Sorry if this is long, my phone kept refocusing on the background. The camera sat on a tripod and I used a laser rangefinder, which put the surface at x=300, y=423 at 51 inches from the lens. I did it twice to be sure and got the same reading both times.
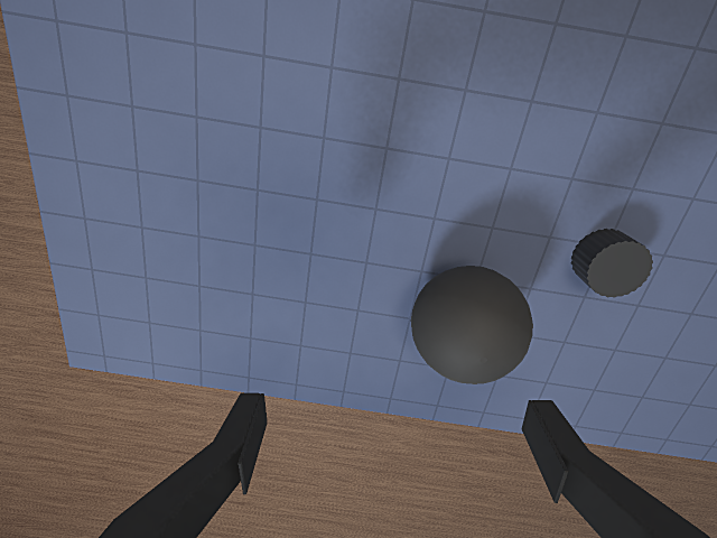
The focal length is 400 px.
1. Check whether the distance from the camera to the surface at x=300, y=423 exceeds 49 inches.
yes
